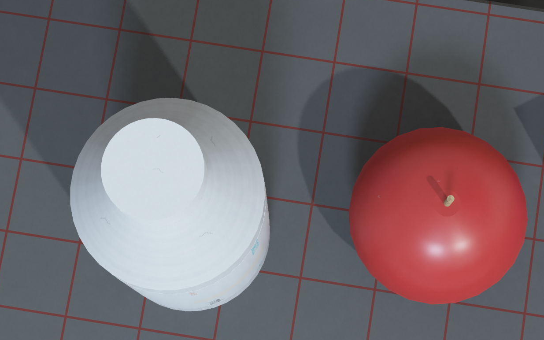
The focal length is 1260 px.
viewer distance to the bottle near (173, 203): 36.2 cm.
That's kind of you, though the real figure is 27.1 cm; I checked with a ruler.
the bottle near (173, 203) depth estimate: 27.1 cm.
